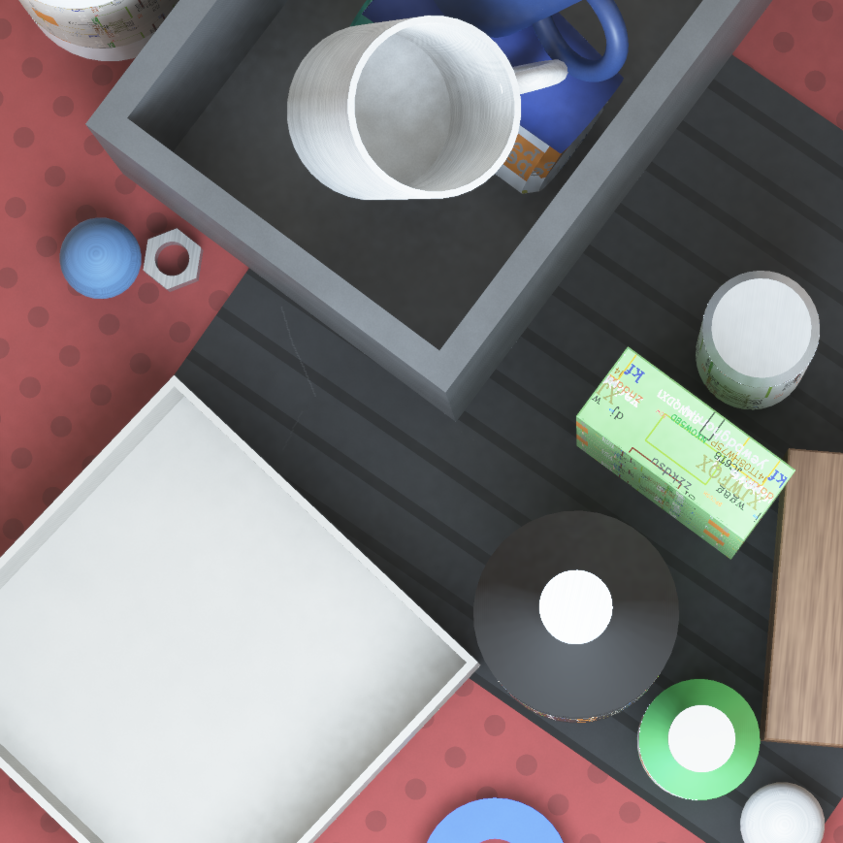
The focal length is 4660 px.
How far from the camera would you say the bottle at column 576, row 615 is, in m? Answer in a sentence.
I'd say 1.91 meters.
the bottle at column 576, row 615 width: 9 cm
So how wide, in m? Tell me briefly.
0.09 meters
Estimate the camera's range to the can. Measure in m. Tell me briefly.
2.15 meters.
